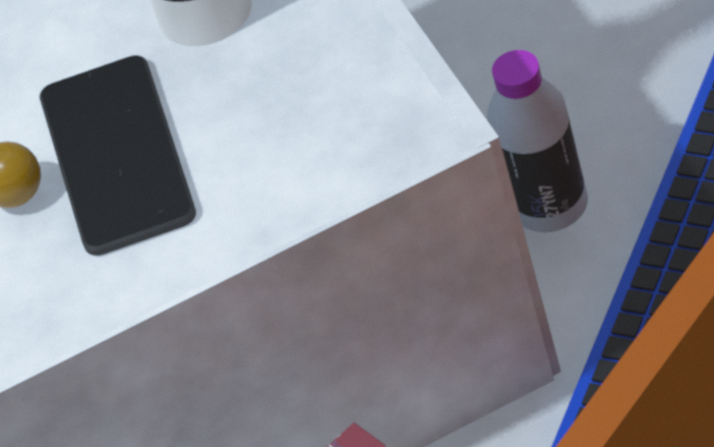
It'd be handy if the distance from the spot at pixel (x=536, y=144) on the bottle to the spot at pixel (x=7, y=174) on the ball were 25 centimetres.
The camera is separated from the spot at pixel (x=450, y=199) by 216 centimetres.
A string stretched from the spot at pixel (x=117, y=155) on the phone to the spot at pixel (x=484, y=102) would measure 37 centimetres.
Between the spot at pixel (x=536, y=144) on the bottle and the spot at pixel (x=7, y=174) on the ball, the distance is 36 centimetres.
